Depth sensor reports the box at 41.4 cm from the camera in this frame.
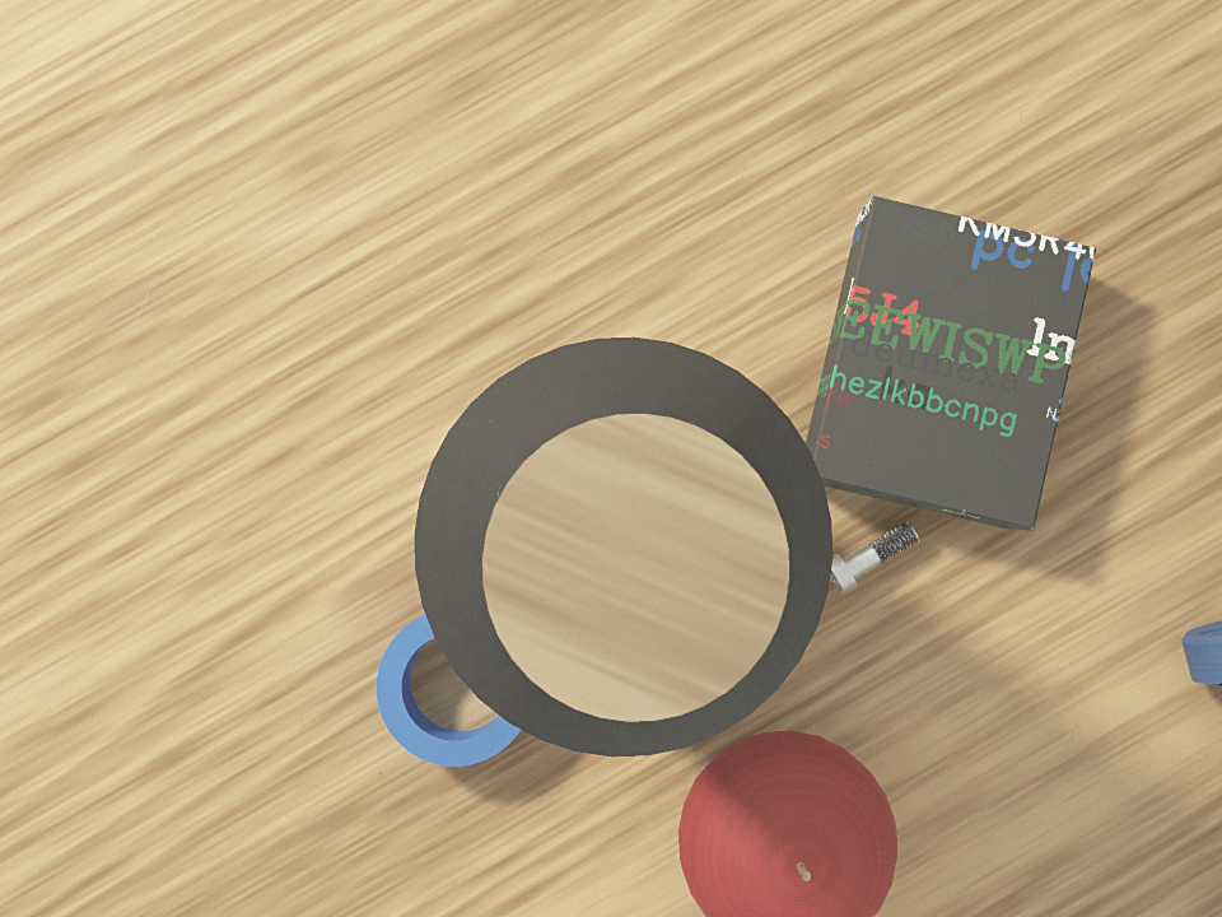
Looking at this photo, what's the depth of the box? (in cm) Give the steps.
Distance from the camera: about 41.4 cm, as given
So the depth is 41.4 cm.
